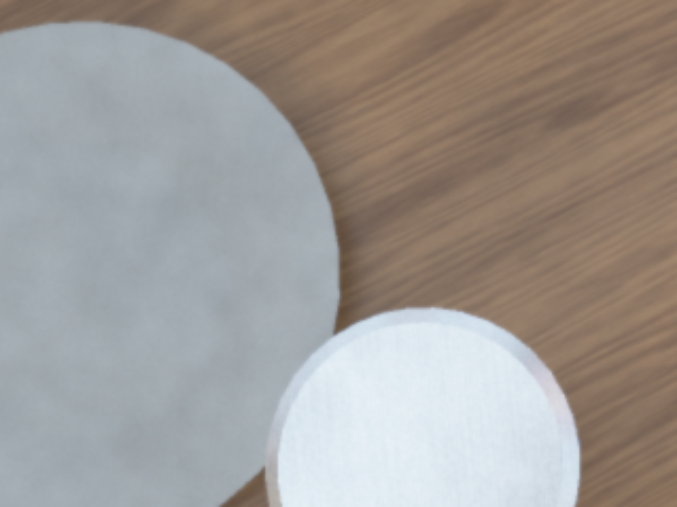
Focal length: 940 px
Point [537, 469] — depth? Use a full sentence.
Relative to the camera, point [537, 469] sits at a depth of 0.208 meters.
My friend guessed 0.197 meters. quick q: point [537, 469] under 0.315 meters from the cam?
Yes.
